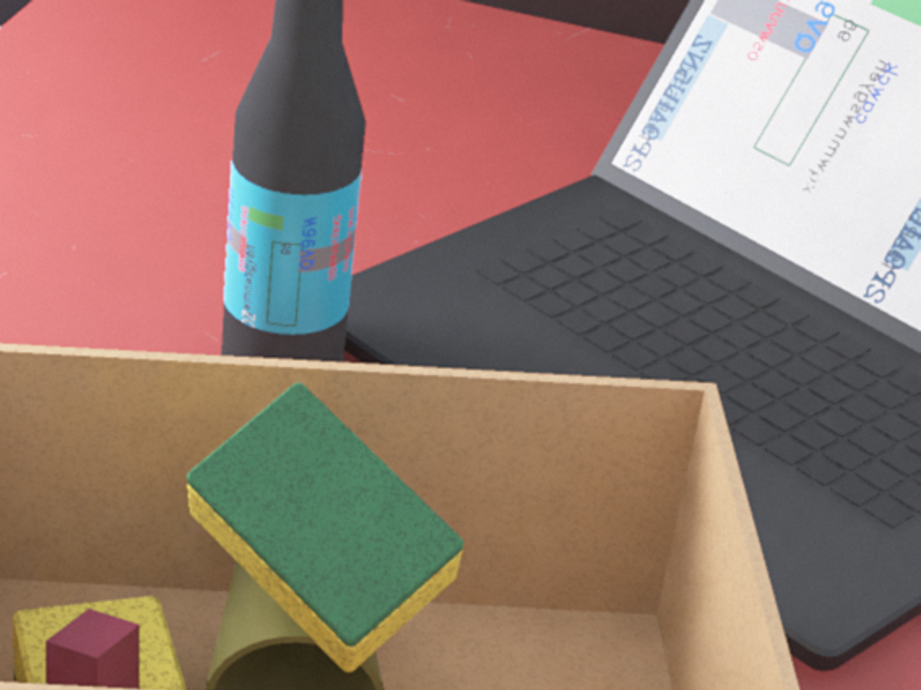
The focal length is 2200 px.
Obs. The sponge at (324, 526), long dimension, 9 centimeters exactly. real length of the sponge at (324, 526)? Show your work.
True size ≈ 9.0 cm (given)
No estimate is needed, so the answer is 9.0 cm.
